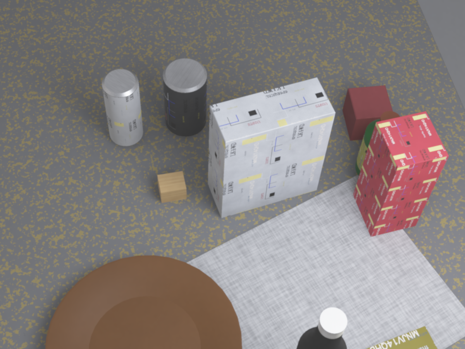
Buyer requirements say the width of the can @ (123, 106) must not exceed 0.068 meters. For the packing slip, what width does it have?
0.052 meters

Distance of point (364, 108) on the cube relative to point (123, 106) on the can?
0.373 meters

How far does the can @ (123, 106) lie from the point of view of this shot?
1.192 meters

